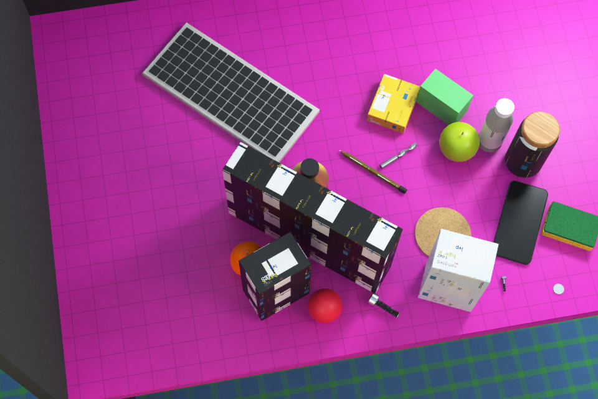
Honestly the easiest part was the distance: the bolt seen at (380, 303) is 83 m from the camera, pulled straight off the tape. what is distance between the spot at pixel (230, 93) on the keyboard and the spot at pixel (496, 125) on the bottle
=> 0.47 m
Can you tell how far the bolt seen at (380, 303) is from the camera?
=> Roughly 1.72 m. The 83 m figure must have the wrong number or unit.
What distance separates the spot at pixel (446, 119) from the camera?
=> 1.84 m
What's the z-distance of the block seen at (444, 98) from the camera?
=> 1.8 m
